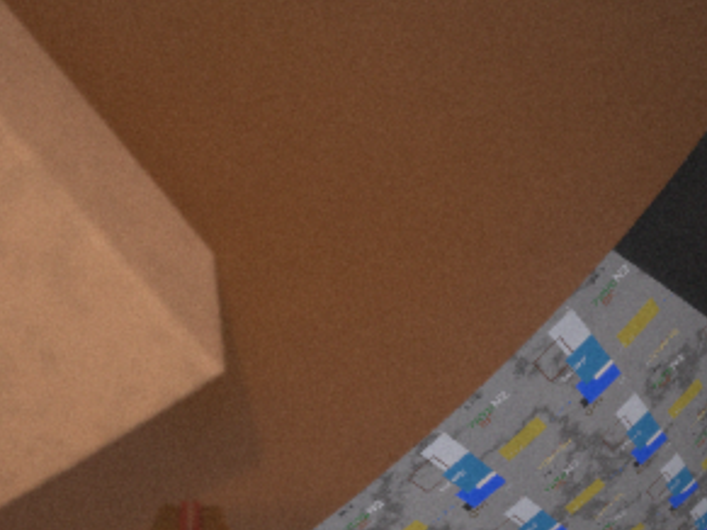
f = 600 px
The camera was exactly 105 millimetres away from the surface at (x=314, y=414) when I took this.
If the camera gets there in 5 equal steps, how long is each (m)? 0.021 m.
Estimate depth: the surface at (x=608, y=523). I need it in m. 1.381 m.
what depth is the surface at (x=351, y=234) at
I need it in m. 0.093 m.
